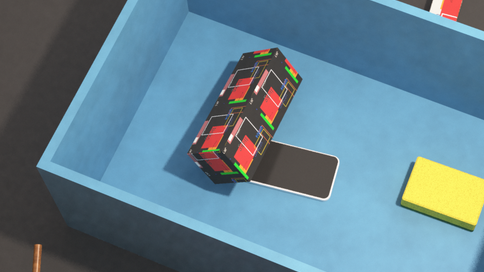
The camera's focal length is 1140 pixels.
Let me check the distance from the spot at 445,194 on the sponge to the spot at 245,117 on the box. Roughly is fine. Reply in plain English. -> Estimated: 0.3 m.
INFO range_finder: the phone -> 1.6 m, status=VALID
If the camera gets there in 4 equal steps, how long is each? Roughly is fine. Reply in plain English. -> Going by the figure you gave, it's 0.4 m.
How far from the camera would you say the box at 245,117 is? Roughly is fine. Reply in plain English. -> 1.5 m.
